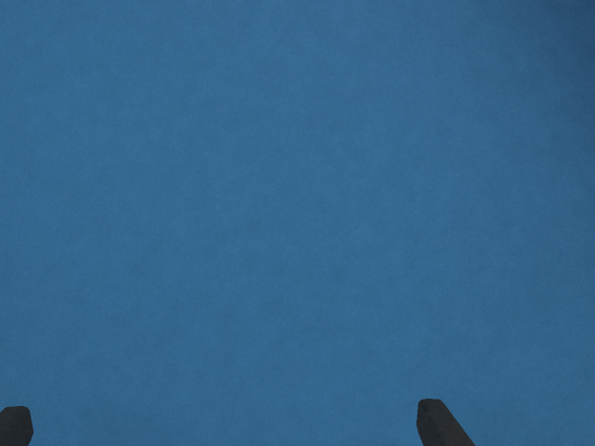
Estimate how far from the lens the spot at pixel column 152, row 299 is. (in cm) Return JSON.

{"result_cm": 10.4}

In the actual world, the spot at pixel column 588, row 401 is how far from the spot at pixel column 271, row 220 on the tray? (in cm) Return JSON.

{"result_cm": 8.8}

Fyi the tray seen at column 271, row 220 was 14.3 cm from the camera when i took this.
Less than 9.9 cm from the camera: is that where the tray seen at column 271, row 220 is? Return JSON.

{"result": false}

